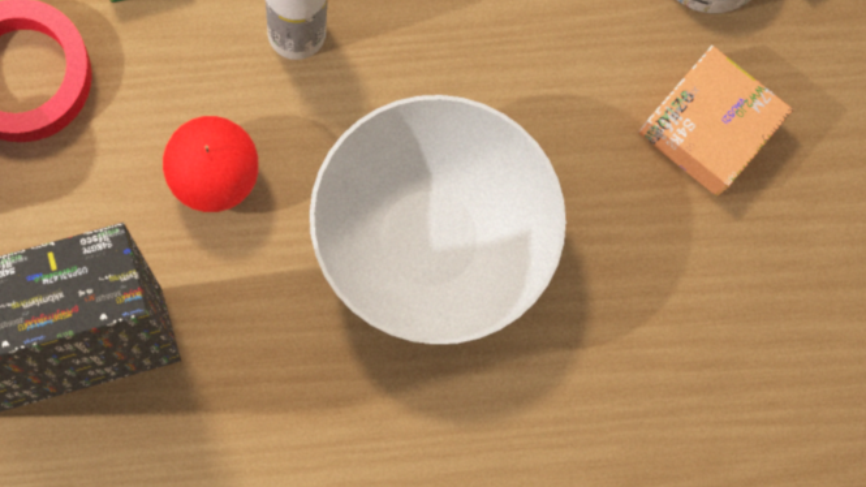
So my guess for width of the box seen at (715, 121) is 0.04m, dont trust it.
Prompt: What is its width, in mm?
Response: Approximately 76 mm

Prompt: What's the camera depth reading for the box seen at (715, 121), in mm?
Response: Approximately 939 mm

